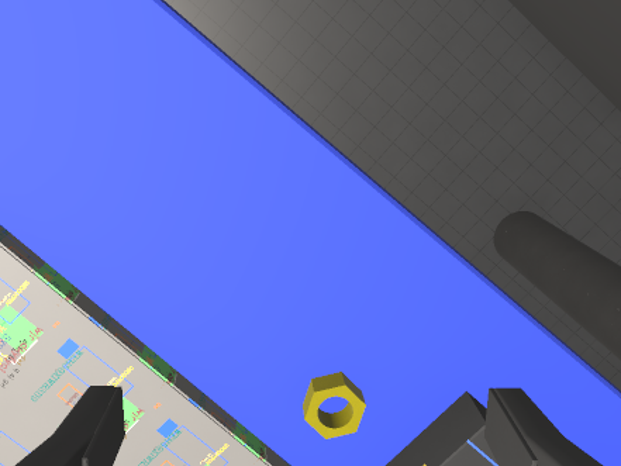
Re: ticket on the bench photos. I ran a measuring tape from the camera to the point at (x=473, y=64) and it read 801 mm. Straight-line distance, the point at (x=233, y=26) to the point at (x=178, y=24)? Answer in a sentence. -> As the crow flies, the point at (x=233, y=26) to the point at (x=178, y=24) is 584 mm.
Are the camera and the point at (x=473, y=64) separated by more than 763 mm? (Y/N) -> Y
